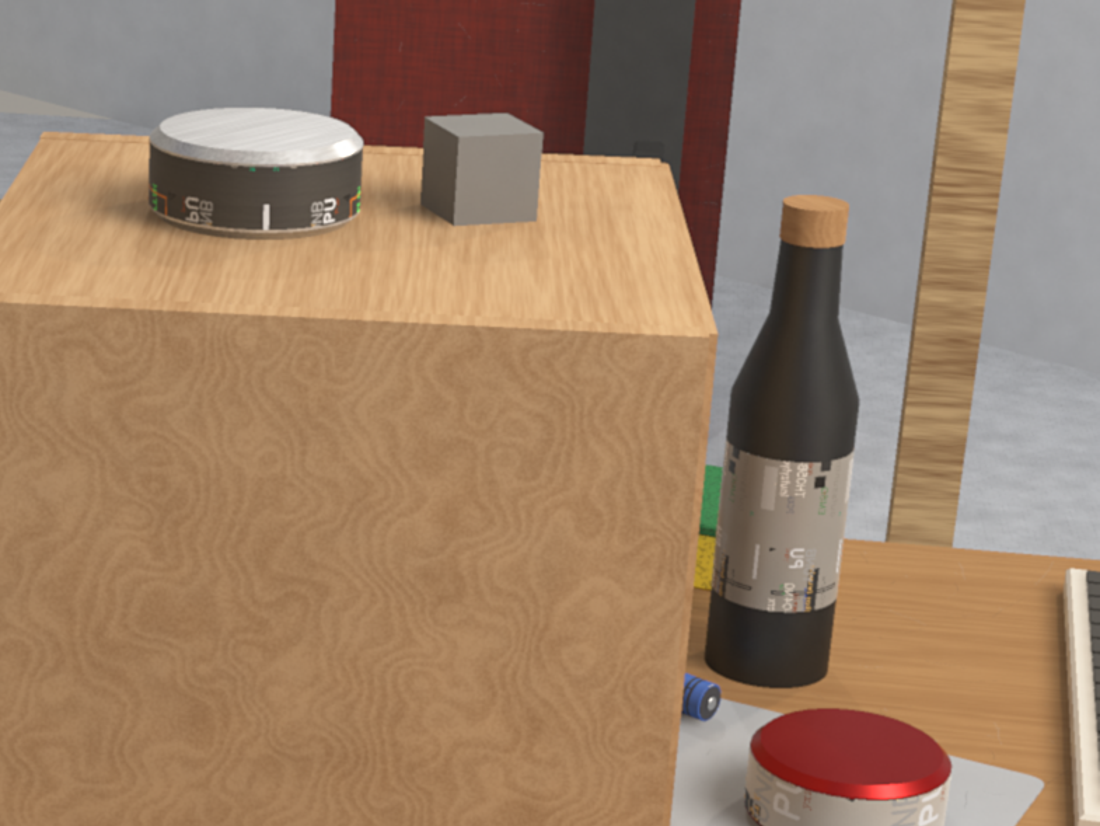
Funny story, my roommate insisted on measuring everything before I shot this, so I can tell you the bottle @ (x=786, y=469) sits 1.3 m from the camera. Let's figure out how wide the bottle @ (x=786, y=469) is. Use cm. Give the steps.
Depth ~ 130.0 cm (from the question)
Endpoints: (727, 434), (853, 448)
Size in pixels = sqrt((853 - 727)**2 + (448 - 434)**2) = 127 px
Focal length ~ 2760 px
Physical size = depth * size in pixels / focal length = 130.0 * 127 / 2760 = 6.0 cm
